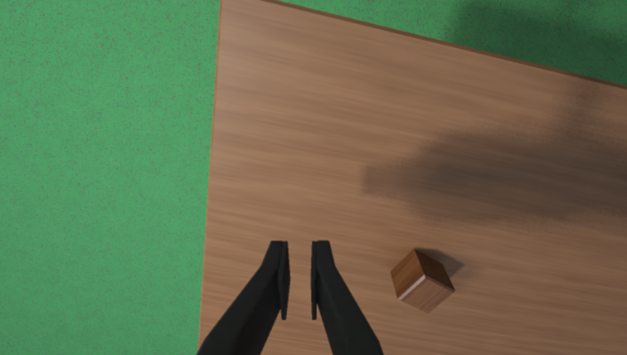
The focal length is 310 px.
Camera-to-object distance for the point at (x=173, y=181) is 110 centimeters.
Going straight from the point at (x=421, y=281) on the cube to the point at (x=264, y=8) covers 19.9 centimeters.
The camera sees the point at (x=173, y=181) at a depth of 110 centimeters.
